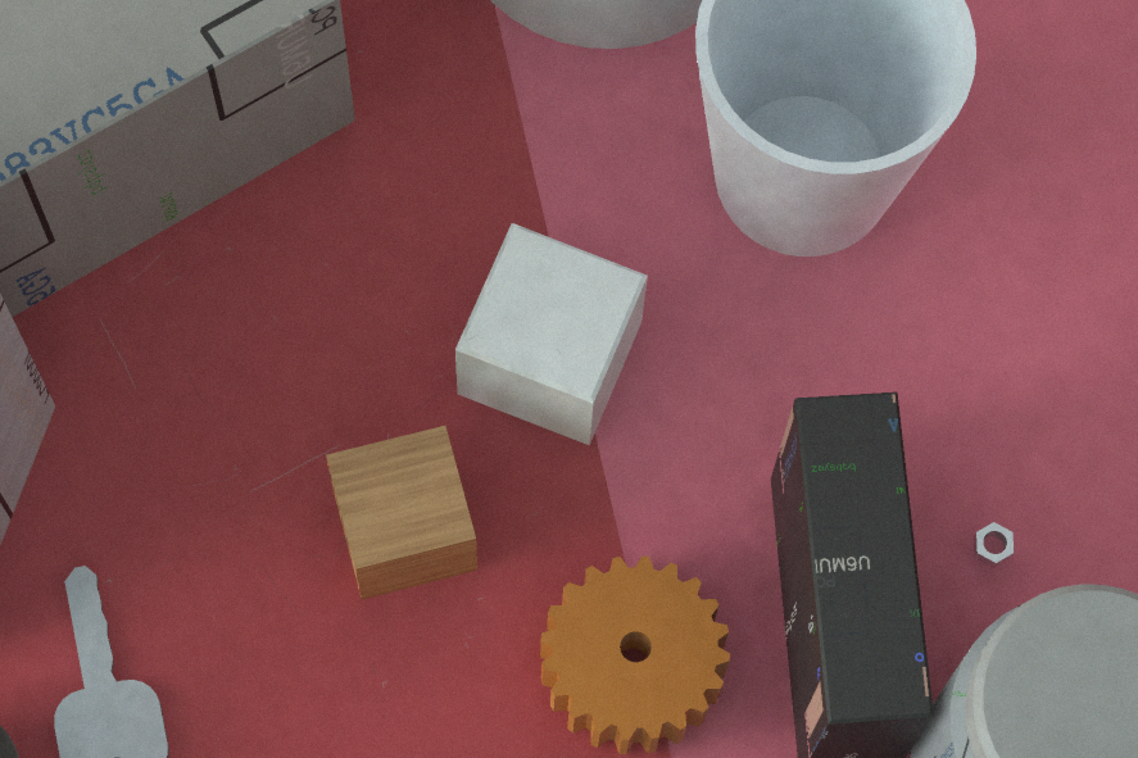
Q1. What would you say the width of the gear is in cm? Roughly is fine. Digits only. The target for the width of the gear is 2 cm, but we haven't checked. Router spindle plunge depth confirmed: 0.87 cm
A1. 4

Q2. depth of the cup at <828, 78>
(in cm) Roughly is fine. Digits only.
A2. 76

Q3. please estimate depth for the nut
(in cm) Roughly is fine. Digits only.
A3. 74

